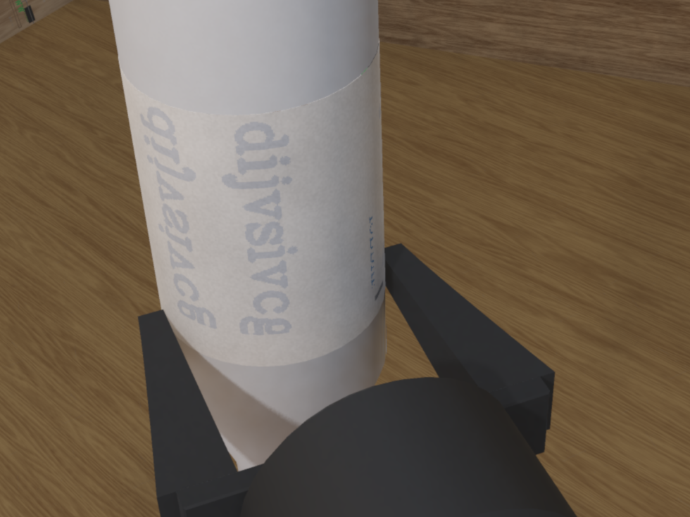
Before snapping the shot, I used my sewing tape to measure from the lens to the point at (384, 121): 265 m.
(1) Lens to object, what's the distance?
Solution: 265 m can't be right. It looks like about 265 centimetres.
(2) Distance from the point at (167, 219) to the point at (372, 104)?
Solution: 6 centimetres
